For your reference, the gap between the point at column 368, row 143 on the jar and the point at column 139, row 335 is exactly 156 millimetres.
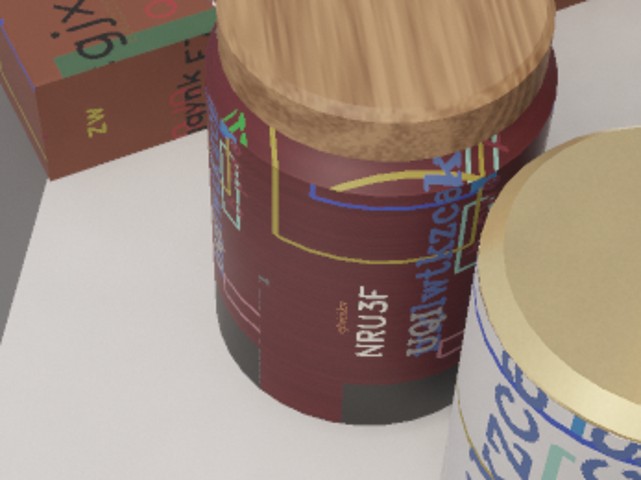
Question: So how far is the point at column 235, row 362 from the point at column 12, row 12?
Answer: 148 millimetres

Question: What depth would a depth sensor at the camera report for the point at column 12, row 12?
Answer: 538 millimetres

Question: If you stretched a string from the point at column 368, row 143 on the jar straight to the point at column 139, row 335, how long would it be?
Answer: 156 millimetres

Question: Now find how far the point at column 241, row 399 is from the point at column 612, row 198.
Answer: 174 millimetres

